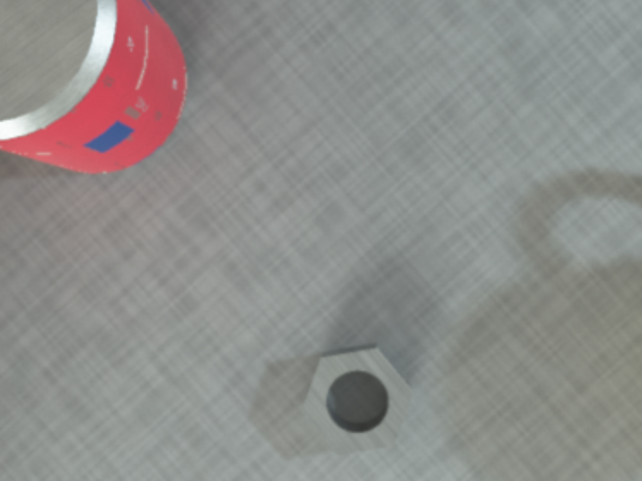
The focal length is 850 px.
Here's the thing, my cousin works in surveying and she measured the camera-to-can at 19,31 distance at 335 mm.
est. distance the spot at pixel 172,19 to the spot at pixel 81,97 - 161 mm
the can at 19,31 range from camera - 335 mm
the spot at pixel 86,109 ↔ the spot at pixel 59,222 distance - 150 mm
